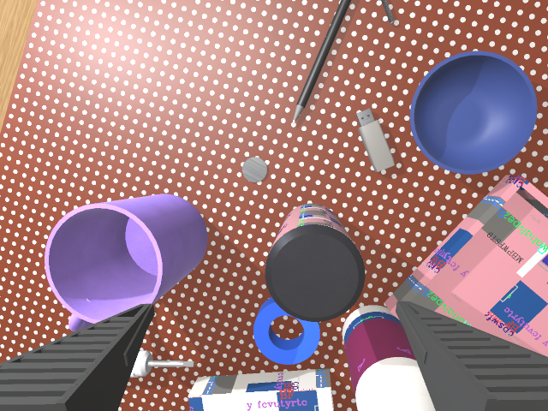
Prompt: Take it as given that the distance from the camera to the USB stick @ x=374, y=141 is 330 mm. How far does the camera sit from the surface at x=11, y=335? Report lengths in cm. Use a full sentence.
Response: The depth at the surface at x=11, y=335 is 40.3 centimetres.

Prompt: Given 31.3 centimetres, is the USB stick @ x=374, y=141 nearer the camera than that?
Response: no

